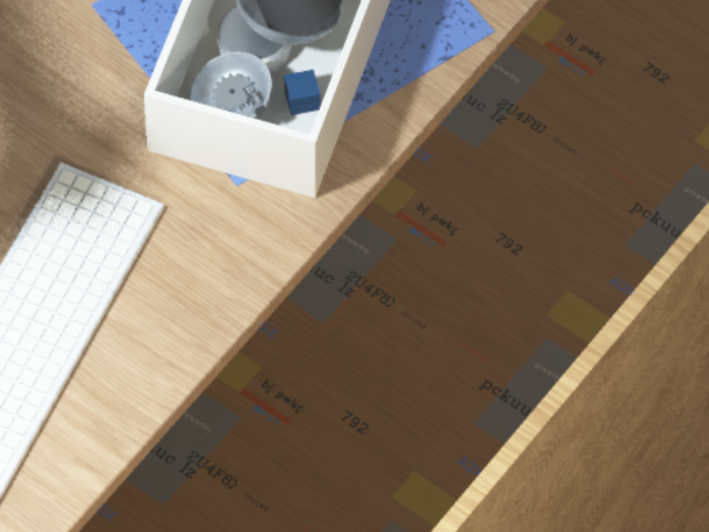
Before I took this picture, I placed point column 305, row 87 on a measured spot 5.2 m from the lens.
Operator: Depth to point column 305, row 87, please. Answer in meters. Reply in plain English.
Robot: Based on your figure, 5.2 m.
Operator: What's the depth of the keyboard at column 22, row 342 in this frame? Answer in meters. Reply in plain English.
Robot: It's 5.06 m away.
